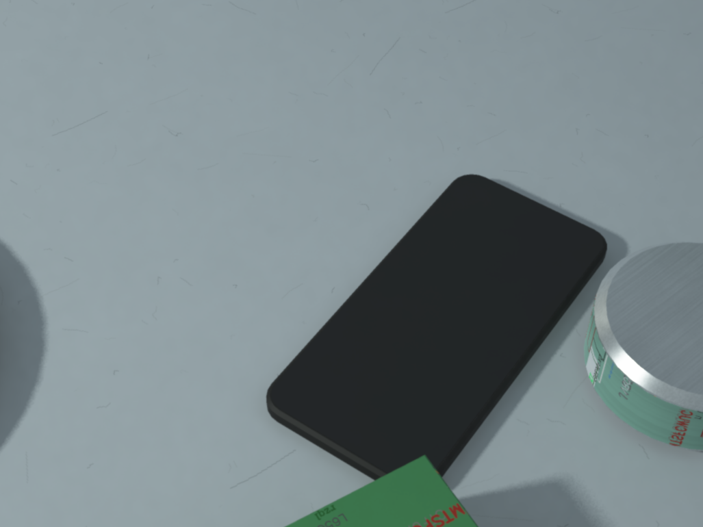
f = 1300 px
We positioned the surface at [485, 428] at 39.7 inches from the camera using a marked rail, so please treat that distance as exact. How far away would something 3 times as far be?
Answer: It works out to 119.1 inches.
